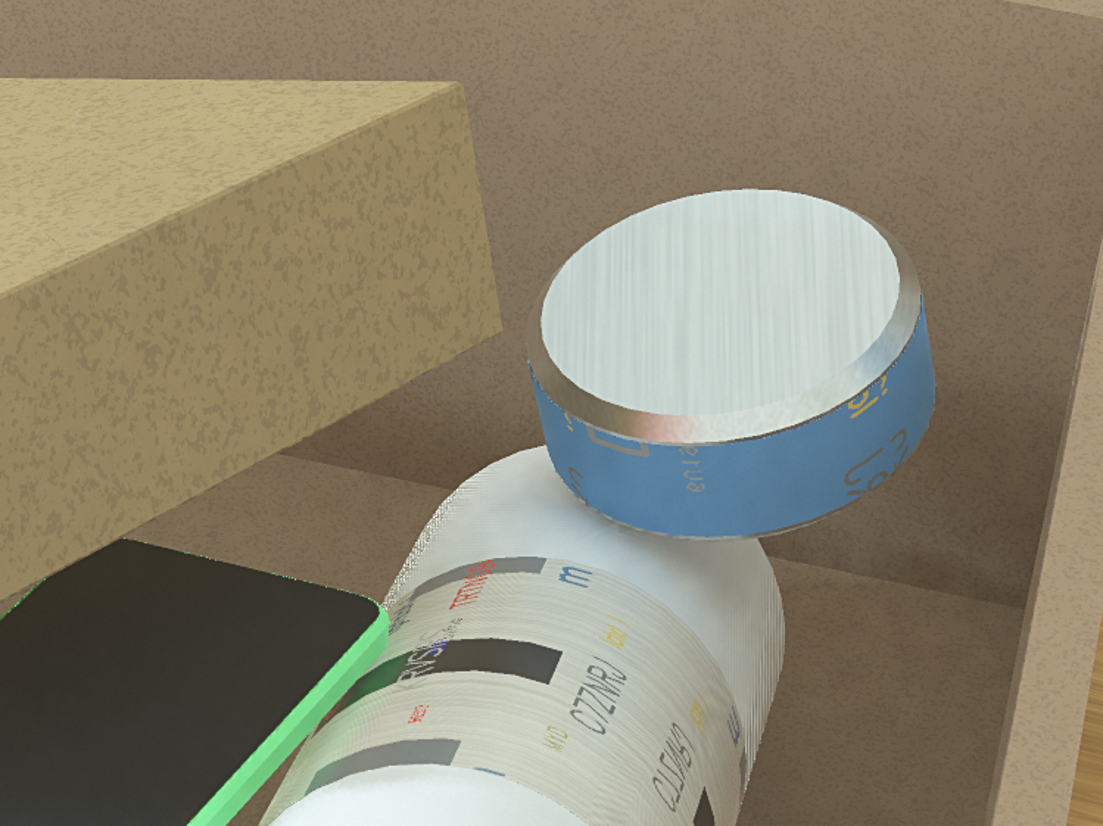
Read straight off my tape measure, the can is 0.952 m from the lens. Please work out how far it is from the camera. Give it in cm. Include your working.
Depth ≈ 95.2 cm (your figure)
No estimate is needed, so the answer is 95.2 cm.
